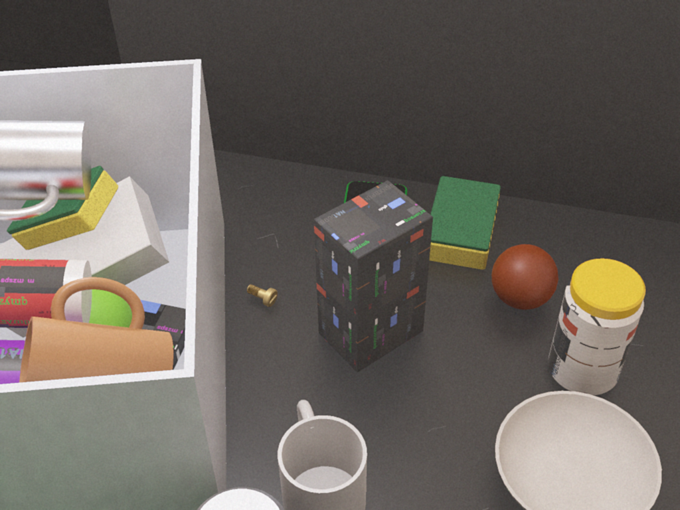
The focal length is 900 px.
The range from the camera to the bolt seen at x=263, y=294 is 92.7 centimeters.
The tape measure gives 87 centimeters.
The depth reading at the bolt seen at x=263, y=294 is 87 centimeters.
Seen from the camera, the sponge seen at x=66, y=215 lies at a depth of 79 centimeters.
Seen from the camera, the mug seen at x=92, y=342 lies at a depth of 63 centimeters.
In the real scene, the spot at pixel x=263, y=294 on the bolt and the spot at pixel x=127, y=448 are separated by 28.4 centimeters, point to point.
